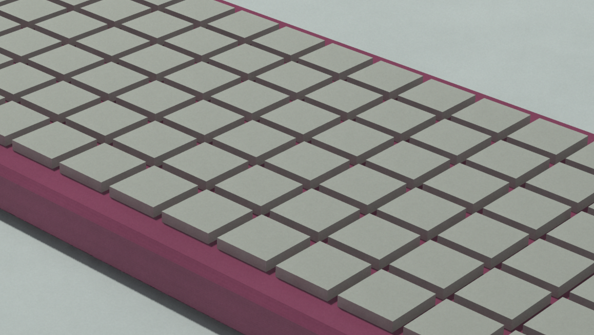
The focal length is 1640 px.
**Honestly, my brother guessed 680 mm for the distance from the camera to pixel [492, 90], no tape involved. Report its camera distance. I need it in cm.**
51.8 cm

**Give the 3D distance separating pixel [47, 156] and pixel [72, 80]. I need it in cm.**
5 cm

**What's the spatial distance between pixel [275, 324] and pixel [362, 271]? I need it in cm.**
2.5 cm

